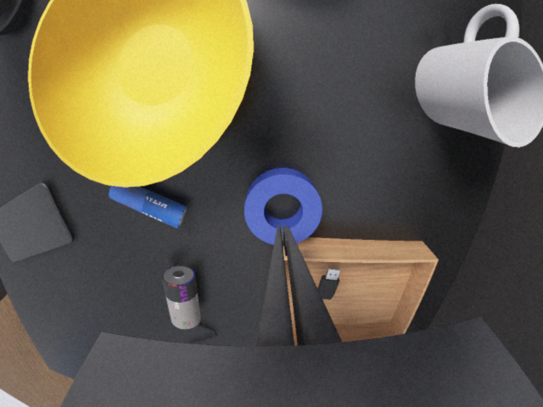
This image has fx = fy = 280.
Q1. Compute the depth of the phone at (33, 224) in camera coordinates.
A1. The distance from the camera to the phone at (33, 224) is 24.3 cm.

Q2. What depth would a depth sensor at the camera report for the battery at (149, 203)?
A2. The distance from the camera to the battery at (149, 203) is 22.1 cm.

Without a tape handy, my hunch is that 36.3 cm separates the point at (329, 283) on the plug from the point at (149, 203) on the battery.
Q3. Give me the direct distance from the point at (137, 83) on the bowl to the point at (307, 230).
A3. Taking depth into account, the point at (137, 83) on the bowl and the point at (307, 230) are 18.9 cm apart.

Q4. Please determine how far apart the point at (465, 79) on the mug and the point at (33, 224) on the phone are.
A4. The segment joining the point at (465, 79) on the mug and the point at (33, 224) on the phone has a length of 42.8 cm.

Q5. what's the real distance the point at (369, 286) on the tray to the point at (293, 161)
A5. The point at (369, 286) on the tray and the point at (293, 161) are 15.8 cm apart.

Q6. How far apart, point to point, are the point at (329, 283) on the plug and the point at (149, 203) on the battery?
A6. The distance from the point at (329, 283) on the plug to the point at (149, 203) on the battery is 18.3 cm.

